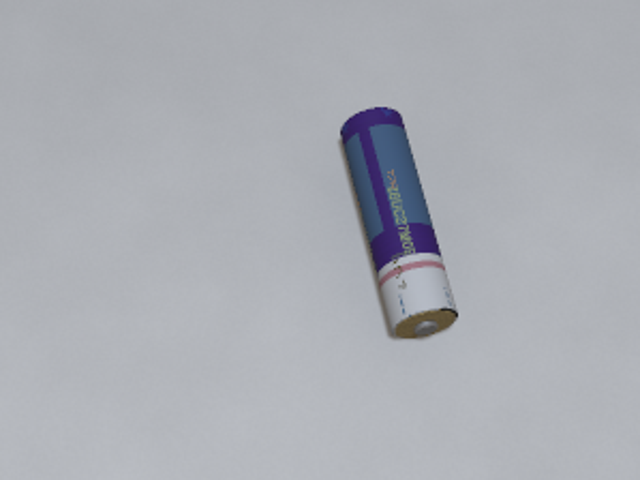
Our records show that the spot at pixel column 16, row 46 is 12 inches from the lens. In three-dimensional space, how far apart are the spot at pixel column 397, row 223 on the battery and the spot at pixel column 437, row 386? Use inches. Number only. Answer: 1.6
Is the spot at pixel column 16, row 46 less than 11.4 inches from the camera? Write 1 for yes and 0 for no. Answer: 0
